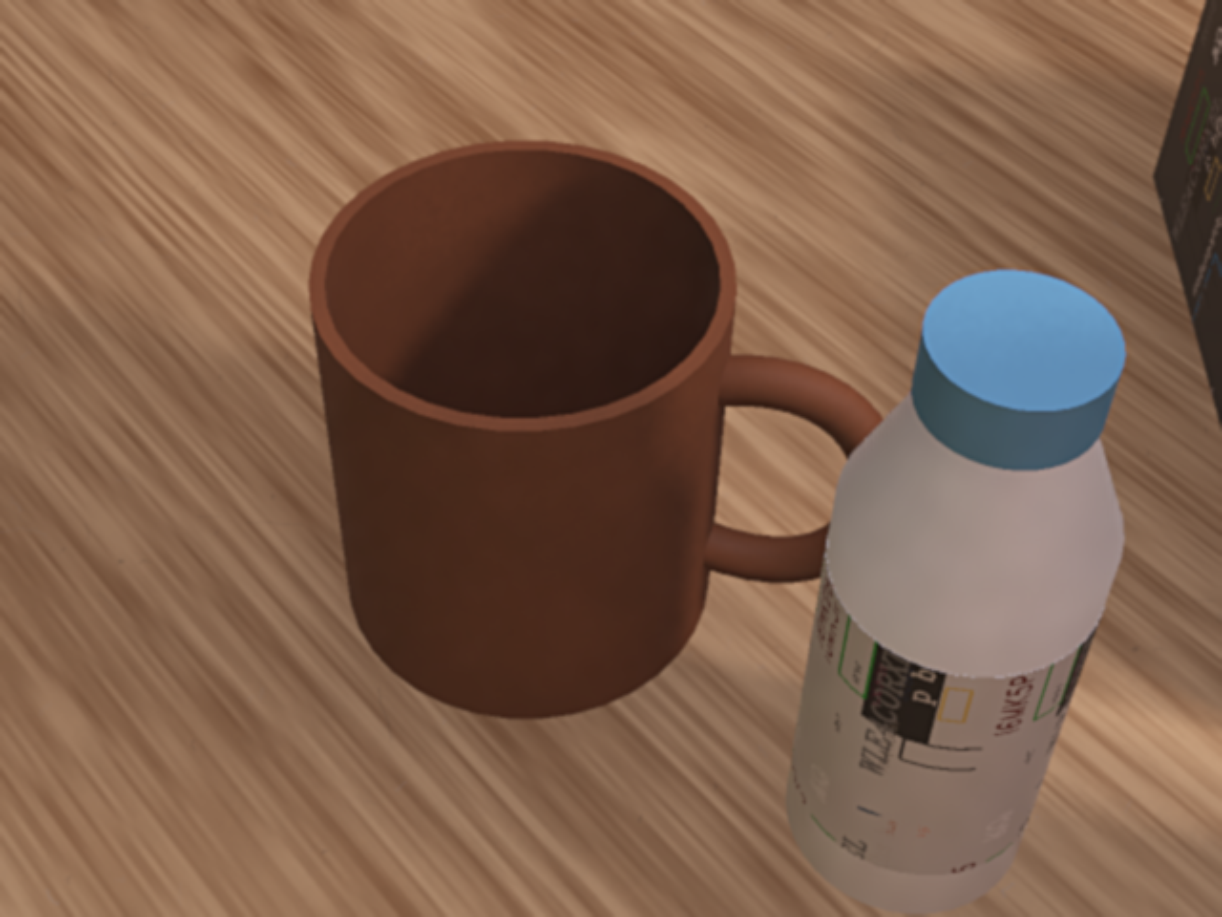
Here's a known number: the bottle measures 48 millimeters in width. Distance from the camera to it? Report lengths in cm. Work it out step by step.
True span = 4.8 cm (as stated)
Edges: (826, 546), (1092, 635)
Span in pixels = √((1092 - 826)² + (635 - 546)²) = 280 px
Focal length ≈ 1870 px
Distance = focal length · true span / span in pixels = 1870 · 4.8 / 280 = 32.1 cm
